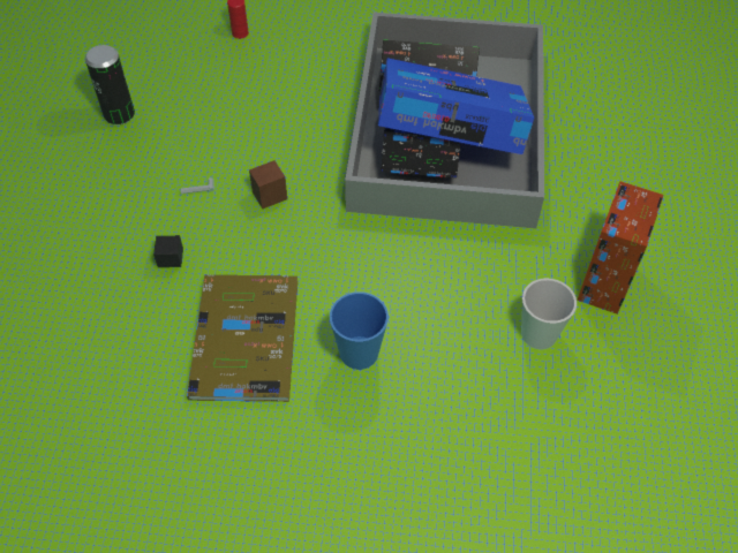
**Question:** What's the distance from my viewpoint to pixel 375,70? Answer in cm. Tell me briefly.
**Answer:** Roughly 158.2 cm from the viewpoint.

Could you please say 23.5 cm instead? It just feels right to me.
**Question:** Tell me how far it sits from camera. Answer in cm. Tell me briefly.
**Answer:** Roughly 158.2 cm.

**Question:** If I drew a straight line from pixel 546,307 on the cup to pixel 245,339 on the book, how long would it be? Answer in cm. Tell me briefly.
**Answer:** approx 42.9 cm

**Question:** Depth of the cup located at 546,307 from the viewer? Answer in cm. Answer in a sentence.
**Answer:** The camera is 125.3 cm from the cup located at 546,307.

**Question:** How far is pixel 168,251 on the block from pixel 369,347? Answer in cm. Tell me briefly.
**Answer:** Straight line: 35 cm.

